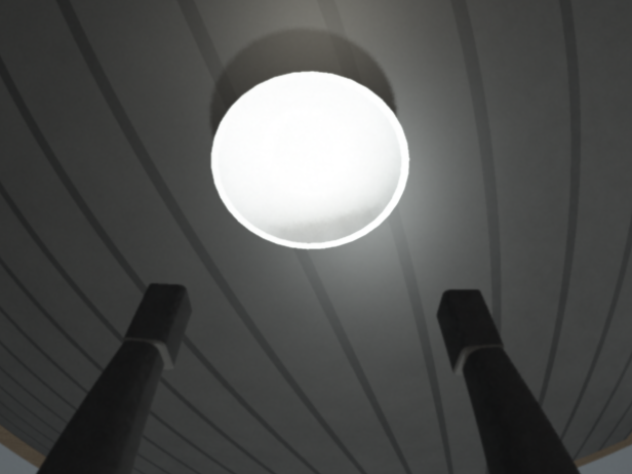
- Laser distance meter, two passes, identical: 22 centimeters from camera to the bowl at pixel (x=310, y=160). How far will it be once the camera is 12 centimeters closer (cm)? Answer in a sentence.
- That comes to 10 centimeters.
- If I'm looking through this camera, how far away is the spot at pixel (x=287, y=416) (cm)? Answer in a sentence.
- It's 40.6 centimeters away.
